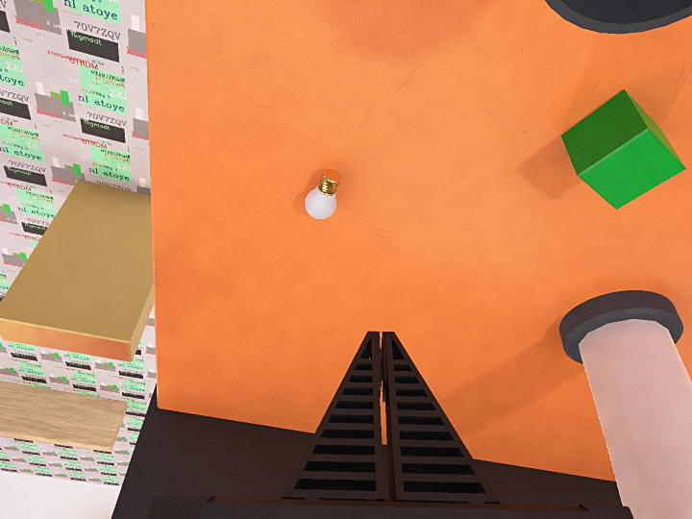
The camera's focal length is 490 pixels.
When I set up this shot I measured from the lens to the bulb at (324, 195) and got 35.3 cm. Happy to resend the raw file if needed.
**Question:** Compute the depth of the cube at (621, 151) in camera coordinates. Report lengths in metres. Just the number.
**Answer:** 0.283

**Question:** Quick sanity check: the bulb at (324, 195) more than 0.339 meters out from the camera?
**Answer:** yes

